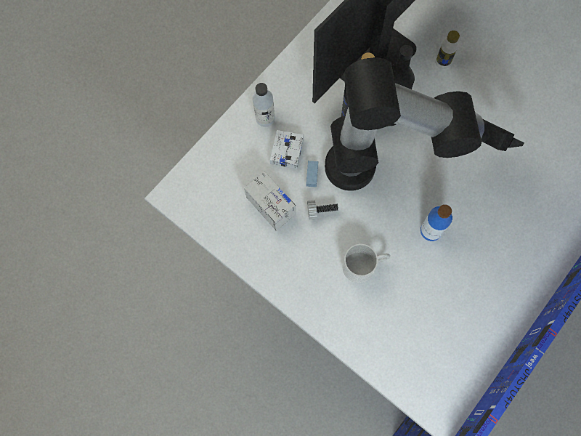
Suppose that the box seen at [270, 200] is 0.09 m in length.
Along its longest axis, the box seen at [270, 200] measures 0.09 m.
